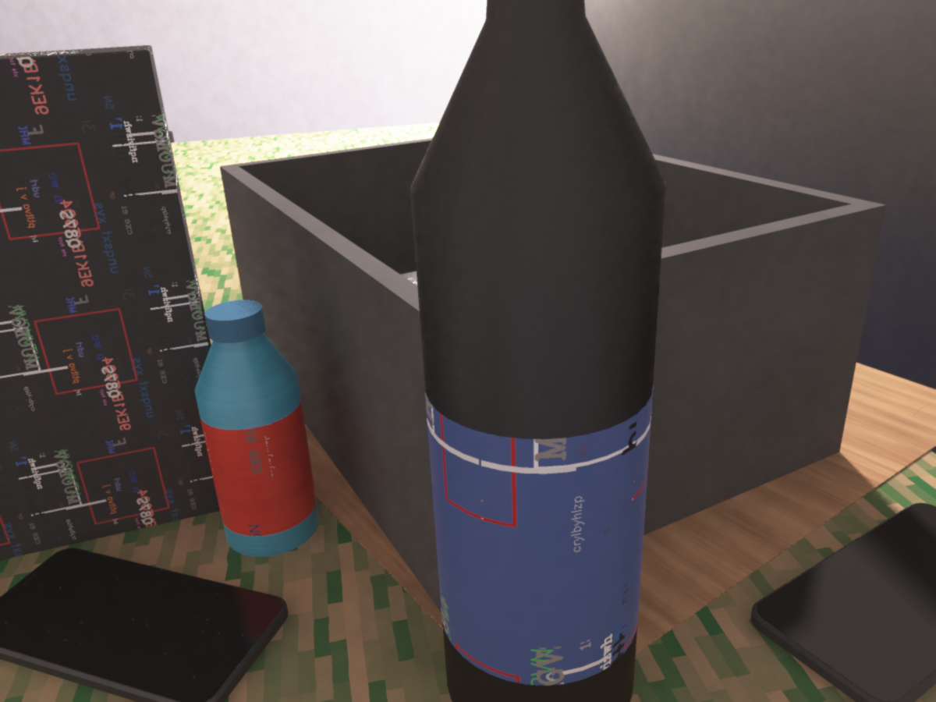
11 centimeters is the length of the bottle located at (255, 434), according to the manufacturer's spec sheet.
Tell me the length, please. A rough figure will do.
11 centimeters
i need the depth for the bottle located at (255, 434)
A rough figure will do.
31 centimeters
